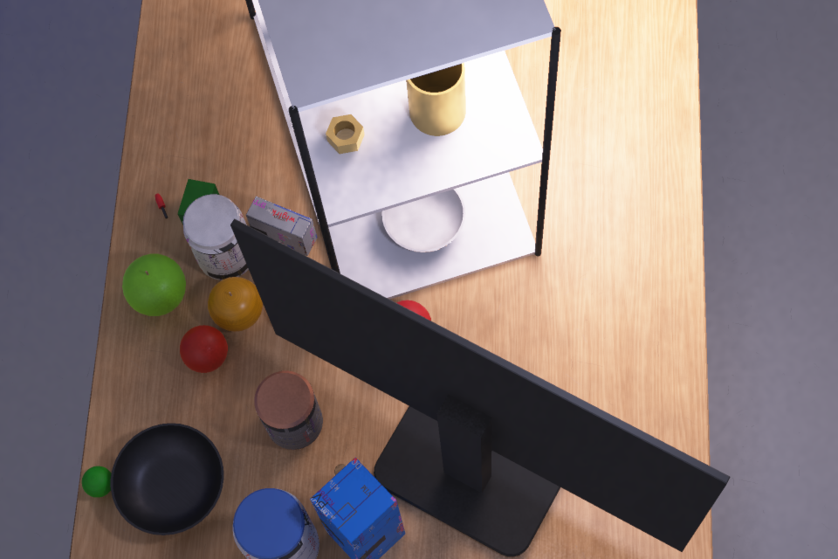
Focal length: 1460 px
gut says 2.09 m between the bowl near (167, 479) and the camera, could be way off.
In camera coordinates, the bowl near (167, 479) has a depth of 1.87 m.
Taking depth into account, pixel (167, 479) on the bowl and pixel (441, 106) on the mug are 0.61 m apart.
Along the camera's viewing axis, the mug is 1.64 m out.
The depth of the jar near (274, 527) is 1.7 m.
